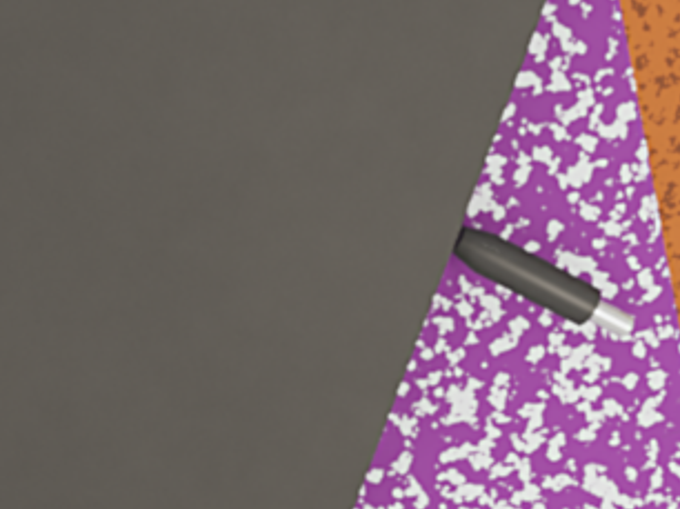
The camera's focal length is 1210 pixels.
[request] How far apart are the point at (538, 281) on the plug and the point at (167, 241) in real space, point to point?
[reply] about 8.4 centimetres
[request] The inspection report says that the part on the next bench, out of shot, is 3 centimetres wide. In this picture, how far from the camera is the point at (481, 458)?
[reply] about 29.5 centimetres
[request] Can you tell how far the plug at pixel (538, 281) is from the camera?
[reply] about 27 centimetres
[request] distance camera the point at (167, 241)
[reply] about 24 centimetres
